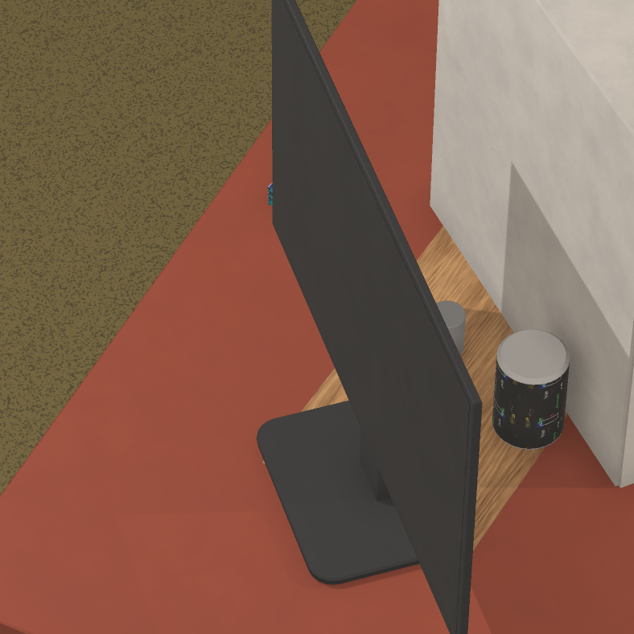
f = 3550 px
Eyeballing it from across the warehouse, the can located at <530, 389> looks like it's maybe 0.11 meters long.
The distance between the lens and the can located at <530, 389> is 3.57 meters.
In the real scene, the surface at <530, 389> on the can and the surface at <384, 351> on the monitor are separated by 0.26 meters, point to point.
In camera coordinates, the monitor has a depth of 3.36 meters.
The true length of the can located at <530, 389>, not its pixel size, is 0.13 meters.
